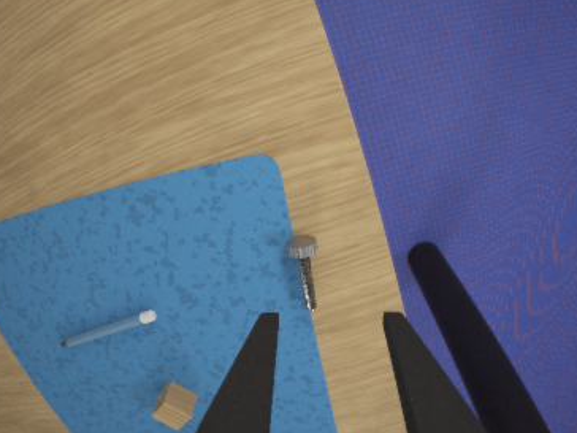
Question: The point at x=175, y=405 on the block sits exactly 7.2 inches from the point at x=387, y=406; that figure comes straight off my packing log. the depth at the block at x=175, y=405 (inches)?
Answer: 11 inches

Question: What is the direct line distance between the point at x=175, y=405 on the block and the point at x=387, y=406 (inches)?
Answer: 7.2 inches

